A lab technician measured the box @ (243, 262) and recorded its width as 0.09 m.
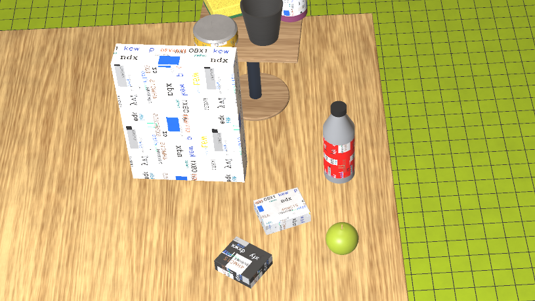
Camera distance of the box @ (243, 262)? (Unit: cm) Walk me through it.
Real size ≈ 9.0 cm (from the question)
Opposite edges: (223, 251), (264, 273)
Size in the image = √((264 − 223)² + (273 − 251)²) = 47 px
Focal length ≈ 1210 px
Depth = focal length × real size / size in the image = 1210 × 9.0 / 47 = 231.7 cm
